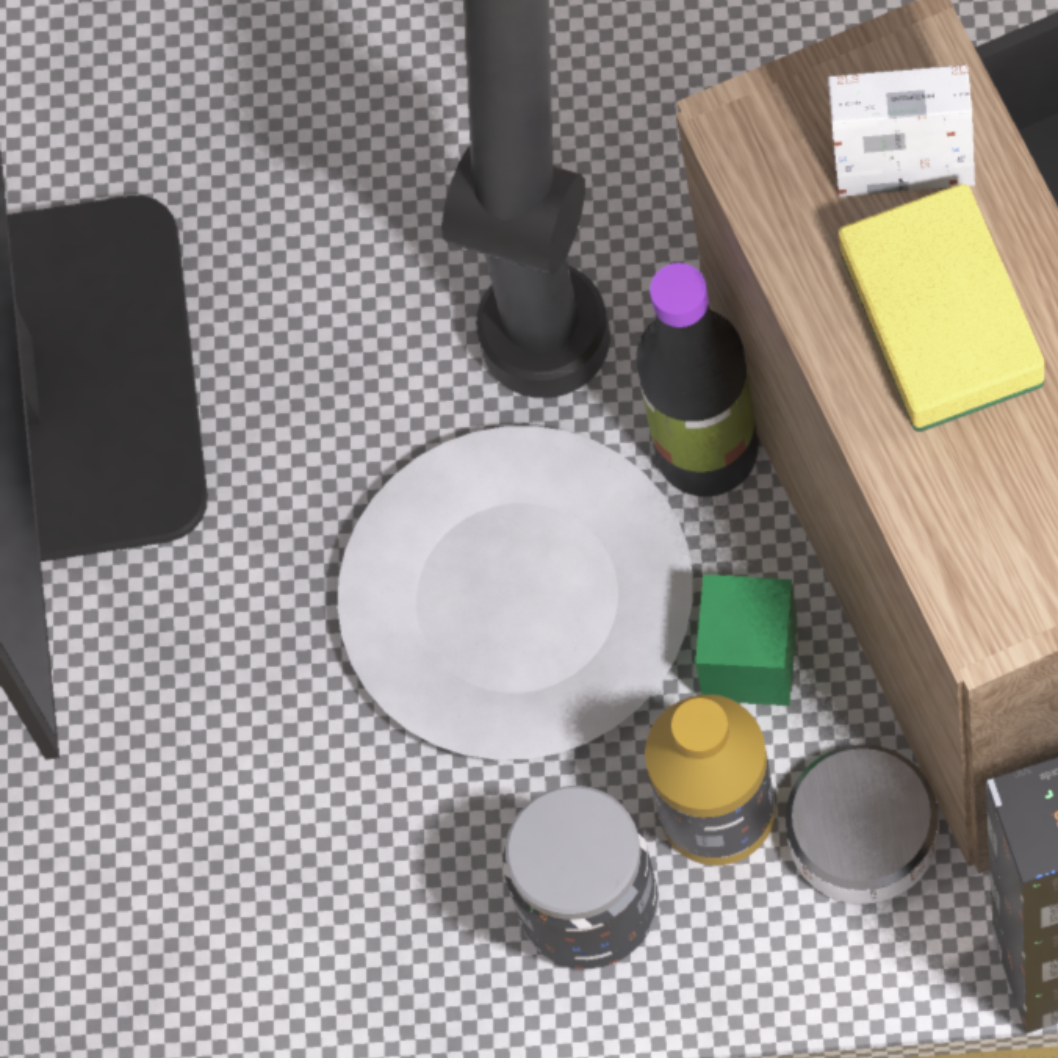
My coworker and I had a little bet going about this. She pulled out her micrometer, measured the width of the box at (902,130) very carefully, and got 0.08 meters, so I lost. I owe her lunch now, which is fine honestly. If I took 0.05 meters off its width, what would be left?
That comes to 0.03 meters.

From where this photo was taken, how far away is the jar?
That's 3.12 meters.

